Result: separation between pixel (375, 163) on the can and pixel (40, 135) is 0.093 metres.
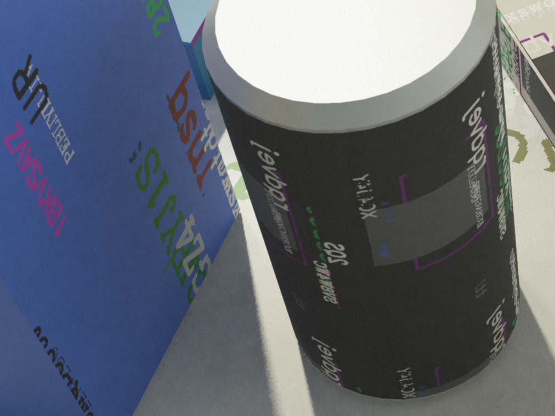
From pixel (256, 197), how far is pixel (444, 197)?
0.054 metres
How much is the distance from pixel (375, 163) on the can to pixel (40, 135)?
0.093 metres
